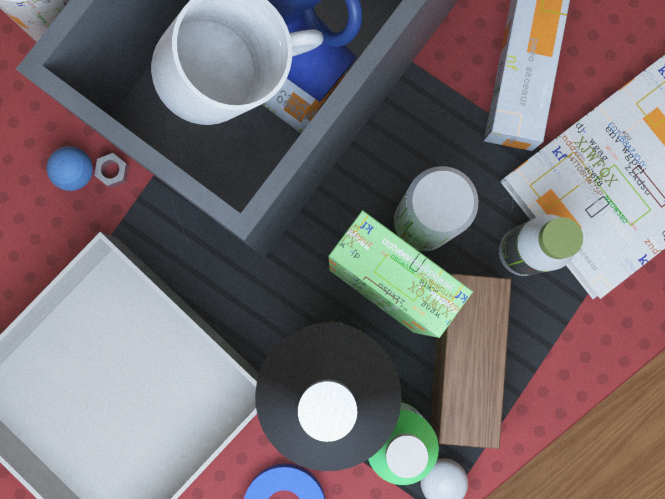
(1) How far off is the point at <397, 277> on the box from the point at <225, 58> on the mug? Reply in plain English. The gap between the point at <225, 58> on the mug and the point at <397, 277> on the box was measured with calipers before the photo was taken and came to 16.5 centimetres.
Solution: No need to estimate: it's 16.5 centimetres.
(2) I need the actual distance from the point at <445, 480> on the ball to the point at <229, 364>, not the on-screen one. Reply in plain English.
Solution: 15.8 centimetres
